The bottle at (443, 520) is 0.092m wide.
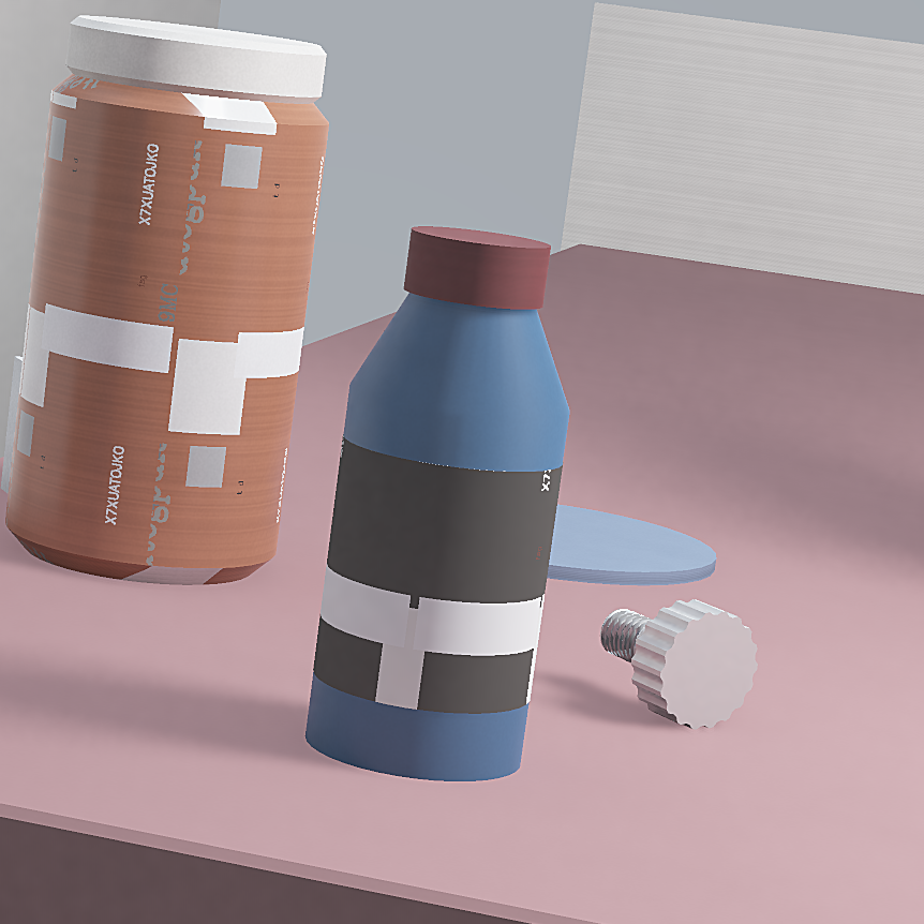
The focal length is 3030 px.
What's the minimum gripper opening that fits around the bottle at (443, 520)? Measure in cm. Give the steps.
Real span = 9.2 cm (given)
No estimate is needed, so the answer is 9.2 cm.
